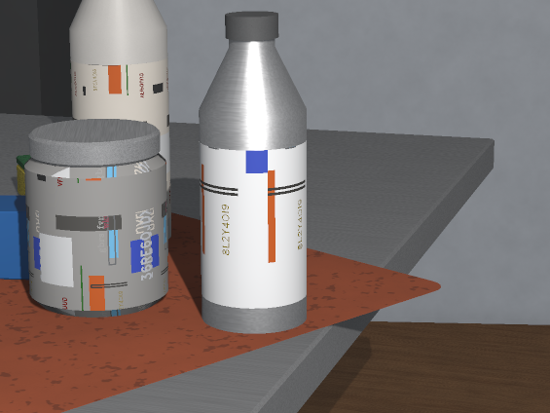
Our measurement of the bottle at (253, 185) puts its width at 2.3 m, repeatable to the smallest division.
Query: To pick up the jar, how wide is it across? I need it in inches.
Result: That'd be about 3.3 inches.
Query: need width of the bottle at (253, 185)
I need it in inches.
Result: That 2.3 m doesn't fit this picture. I'd estimate 2.3 inches.
